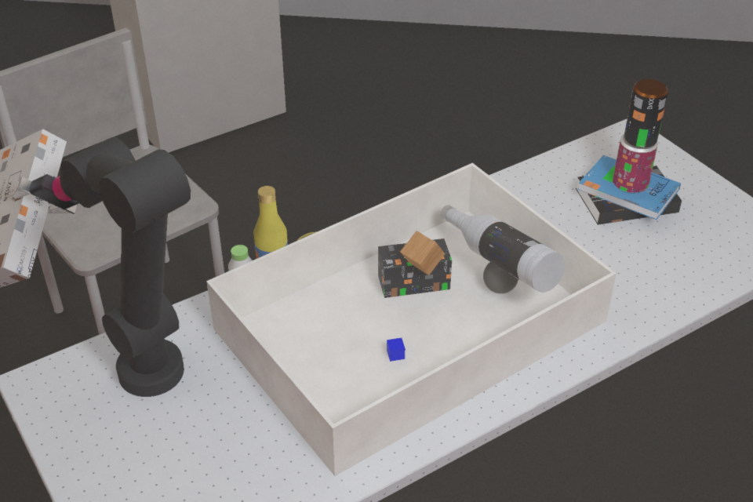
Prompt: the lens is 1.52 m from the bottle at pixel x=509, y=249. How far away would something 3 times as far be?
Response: 4.56 m

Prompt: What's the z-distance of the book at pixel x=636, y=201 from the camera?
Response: around 1.73 m

